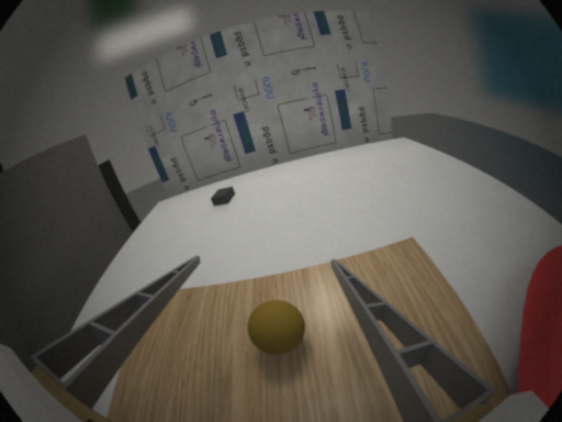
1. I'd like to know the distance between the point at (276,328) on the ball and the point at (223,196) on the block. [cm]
Estimated: 29.7 cm.
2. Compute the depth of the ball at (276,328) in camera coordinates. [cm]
I'd estimate 11 cm.
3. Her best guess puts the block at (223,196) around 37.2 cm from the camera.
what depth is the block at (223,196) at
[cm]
Roughly 37.1 cm from the viewpoint.
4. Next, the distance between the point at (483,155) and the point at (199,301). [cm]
Estimated: 295.3 cm.
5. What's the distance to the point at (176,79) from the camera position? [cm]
It's roughly 44 cm from the lens.
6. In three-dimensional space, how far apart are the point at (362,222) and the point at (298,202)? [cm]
It's about 11.2 cm.
